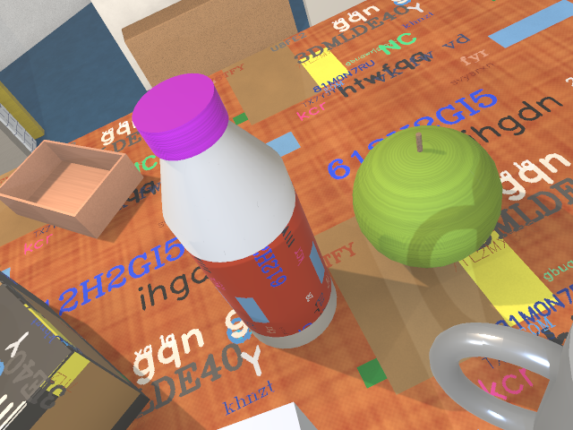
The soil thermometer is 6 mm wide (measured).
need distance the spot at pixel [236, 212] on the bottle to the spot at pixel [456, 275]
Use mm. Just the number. 137
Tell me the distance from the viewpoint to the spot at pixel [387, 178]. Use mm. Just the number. 220
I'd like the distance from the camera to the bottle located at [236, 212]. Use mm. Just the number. 172
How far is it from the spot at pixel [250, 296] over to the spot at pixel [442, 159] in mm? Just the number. 106
